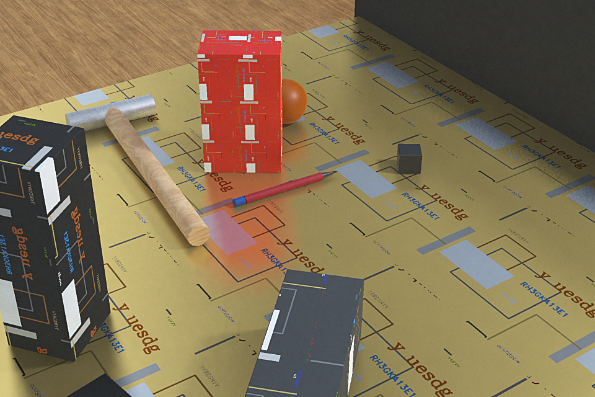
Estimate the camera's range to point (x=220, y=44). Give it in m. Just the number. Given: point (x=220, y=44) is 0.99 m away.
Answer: 0.99
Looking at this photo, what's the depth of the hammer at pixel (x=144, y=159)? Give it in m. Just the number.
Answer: 1.04
